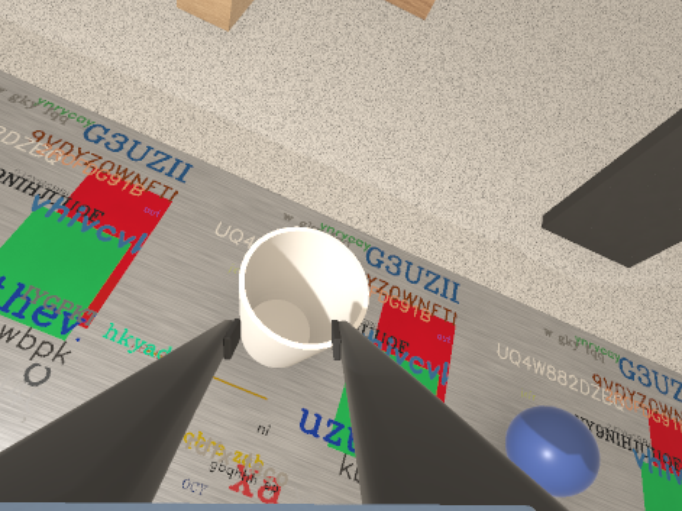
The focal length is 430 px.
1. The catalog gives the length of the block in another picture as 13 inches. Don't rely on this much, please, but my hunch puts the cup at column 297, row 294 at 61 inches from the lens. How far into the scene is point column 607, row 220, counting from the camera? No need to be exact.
Approximately 66 inches.
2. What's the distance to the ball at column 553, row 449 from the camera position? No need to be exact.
Approximately 11 inches.
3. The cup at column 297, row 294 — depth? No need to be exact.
Approximately 12 inches.
